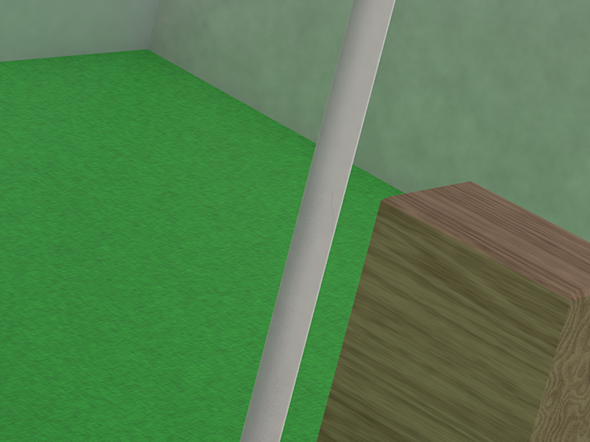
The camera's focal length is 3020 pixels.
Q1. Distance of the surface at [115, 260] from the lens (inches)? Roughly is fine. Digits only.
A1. 145

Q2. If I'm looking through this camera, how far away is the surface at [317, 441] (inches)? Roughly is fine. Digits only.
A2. 86

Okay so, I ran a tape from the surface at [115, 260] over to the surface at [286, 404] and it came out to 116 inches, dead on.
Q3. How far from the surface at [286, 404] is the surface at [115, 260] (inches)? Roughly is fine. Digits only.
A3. 116

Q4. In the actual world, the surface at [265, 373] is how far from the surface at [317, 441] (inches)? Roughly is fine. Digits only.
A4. 57

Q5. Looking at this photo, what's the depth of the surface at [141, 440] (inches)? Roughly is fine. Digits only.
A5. 127

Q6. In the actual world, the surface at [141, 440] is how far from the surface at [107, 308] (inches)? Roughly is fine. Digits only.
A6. 13

